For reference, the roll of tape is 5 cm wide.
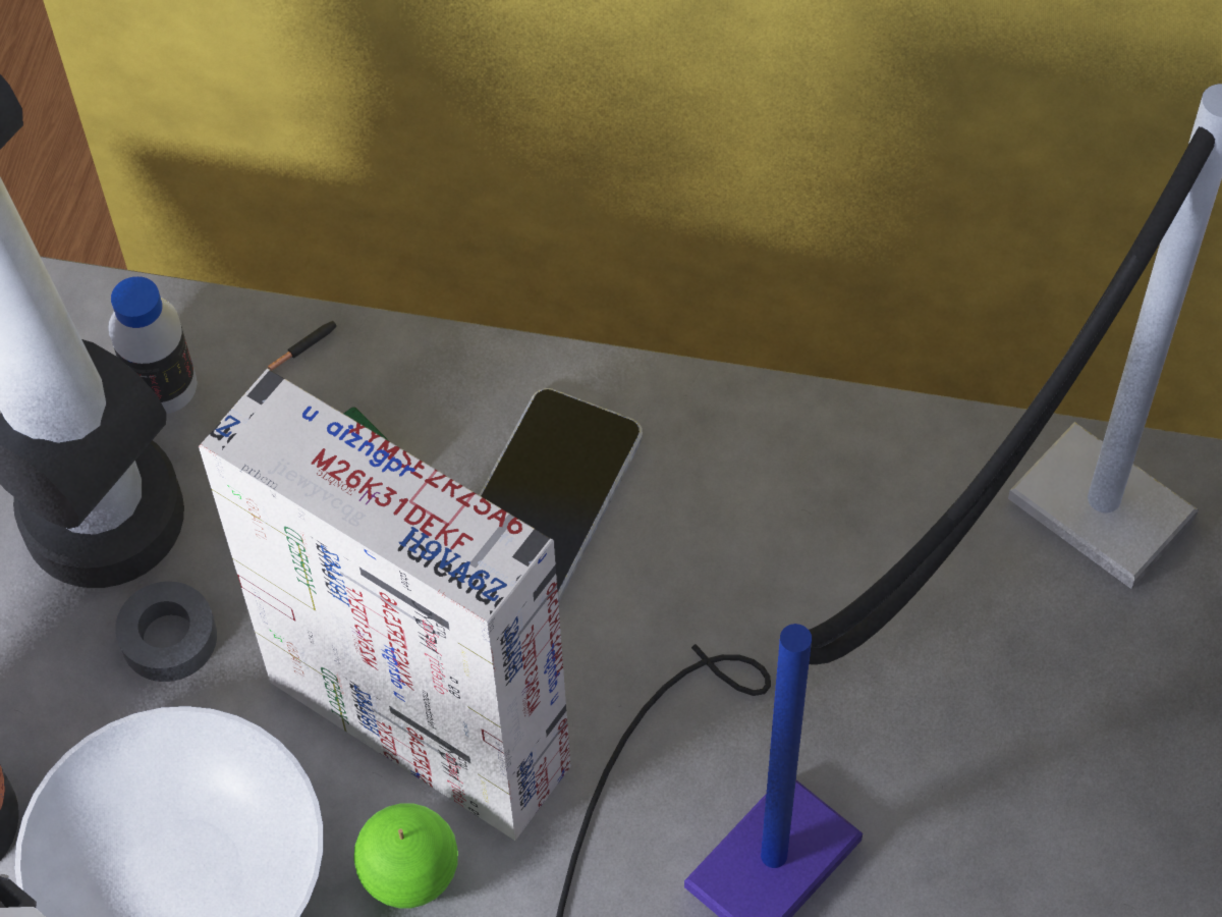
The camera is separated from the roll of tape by 137 cm.
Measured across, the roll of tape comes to 5 cm.
